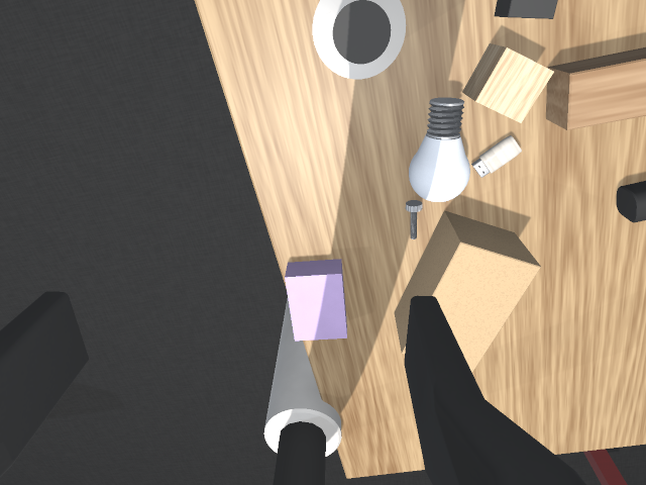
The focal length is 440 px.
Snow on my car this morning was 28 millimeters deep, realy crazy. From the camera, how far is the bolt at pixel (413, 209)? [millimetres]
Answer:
378
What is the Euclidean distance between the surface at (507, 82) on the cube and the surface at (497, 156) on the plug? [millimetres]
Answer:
67
